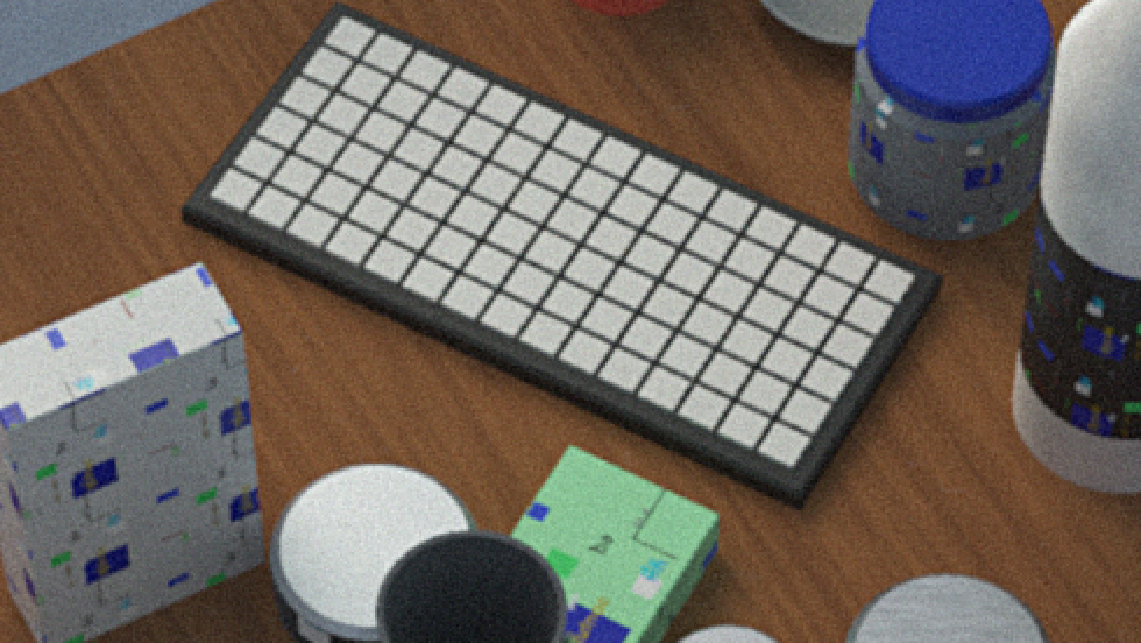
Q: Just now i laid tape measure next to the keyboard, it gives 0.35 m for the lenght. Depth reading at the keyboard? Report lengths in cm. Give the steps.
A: Real span ≈ 35.0 cm (your figure)
Edges: (259, 107), (873, 394)
Span in the image = √((873 − 259)² + (394 − 107)²) = 678 px
Focal length ≈ 5000 px
Depth = focal length × real span / span in the image = 5000 × 35.0 / 678 = 258.1 cm
